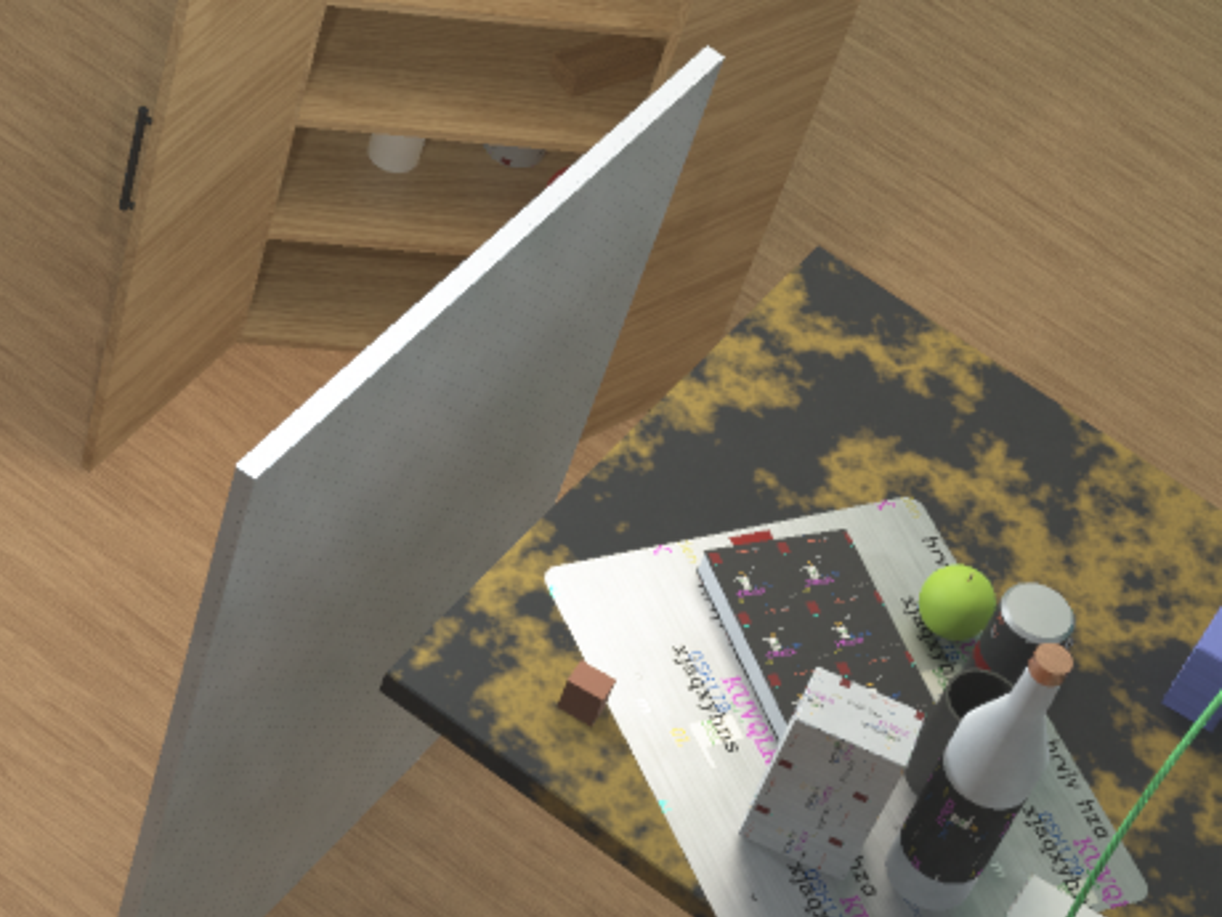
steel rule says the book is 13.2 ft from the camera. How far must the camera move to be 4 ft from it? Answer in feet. That would be 9.2 ft.
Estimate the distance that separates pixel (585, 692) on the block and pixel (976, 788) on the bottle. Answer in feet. 1.5 ft
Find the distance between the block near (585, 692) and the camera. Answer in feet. 12.7 ft from the camera.
